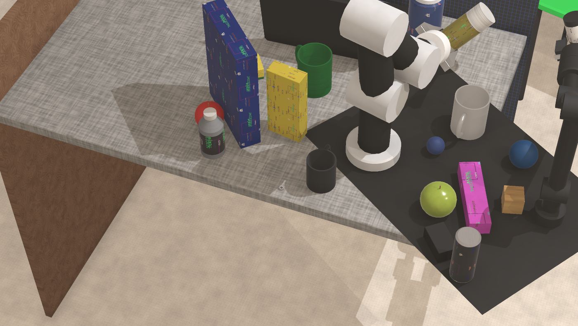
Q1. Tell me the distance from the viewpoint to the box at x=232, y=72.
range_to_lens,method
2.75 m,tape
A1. 2.75 m

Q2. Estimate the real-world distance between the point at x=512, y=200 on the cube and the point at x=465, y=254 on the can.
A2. 0.28 m

